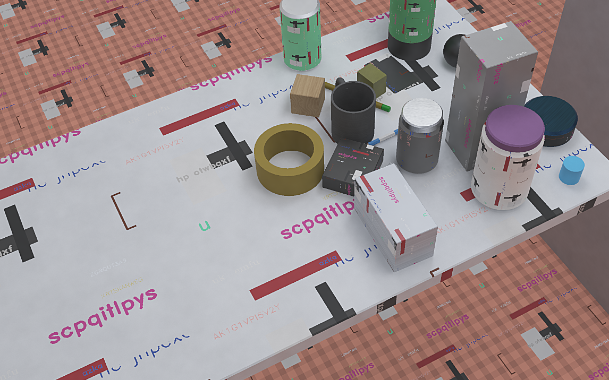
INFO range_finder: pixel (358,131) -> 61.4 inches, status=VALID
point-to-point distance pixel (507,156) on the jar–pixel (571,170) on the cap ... 7.9 inches
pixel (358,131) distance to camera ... 61.4 inches
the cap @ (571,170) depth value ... 58.7 inches
